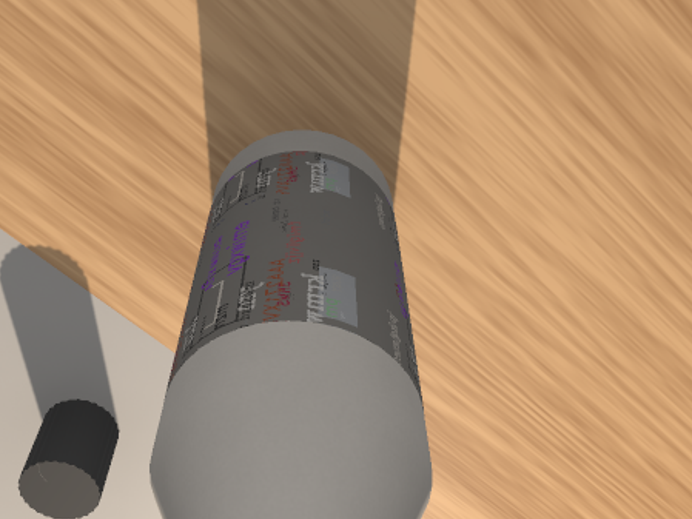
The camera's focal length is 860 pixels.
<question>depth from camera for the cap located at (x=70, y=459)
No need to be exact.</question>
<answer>About 27 cm</answer>
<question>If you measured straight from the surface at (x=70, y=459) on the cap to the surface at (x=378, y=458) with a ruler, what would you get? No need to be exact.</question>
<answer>About 16 cm</answer>
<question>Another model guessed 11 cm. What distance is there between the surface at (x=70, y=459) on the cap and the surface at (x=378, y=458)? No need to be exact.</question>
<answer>About 16 cm</answer>
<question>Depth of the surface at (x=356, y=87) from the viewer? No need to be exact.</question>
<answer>About 24 cm</answer>
